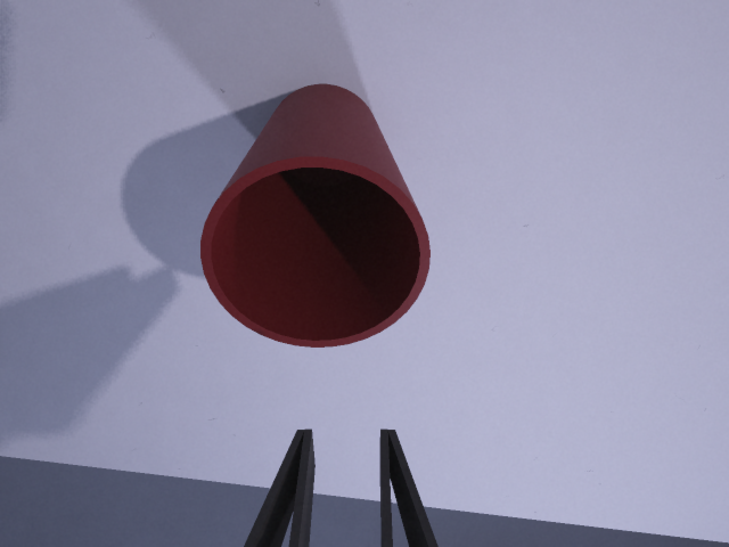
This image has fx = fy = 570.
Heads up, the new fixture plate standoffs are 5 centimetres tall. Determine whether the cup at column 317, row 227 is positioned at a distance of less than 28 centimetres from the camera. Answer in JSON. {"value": true}
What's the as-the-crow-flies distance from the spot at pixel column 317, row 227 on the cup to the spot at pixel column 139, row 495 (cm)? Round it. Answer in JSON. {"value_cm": 202}
